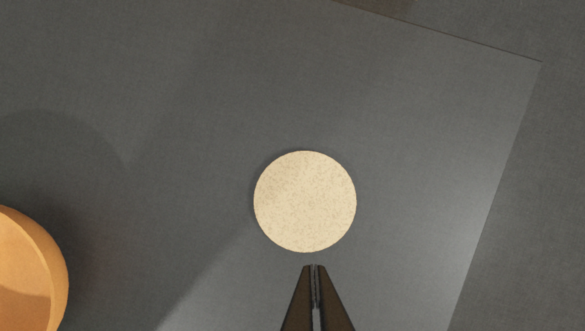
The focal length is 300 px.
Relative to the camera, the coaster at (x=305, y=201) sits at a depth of 0.261 m.
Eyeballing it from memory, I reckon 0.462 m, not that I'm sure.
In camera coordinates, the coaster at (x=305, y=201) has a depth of 0.261 m.
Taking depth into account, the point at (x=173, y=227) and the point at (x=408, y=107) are 0.229 m apart.
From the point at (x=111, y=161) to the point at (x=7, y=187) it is 0.1 m.
